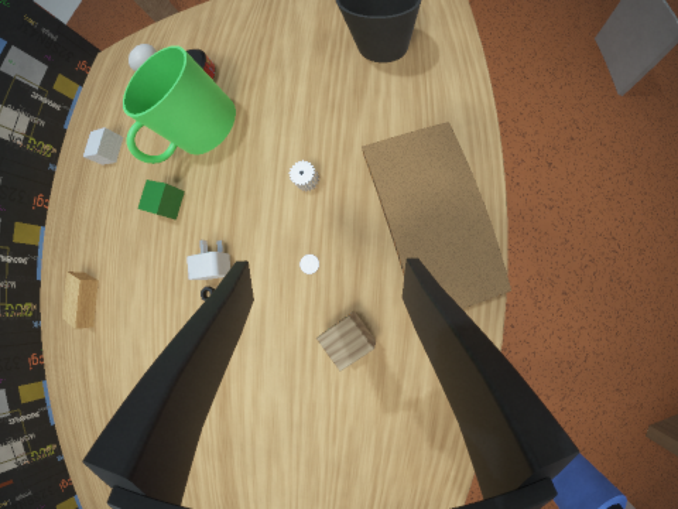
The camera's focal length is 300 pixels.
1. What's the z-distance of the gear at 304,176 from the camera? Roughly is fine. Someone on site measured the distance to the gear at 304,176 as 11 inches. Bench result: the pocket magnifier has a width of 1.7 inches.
Depth: 11 inches.
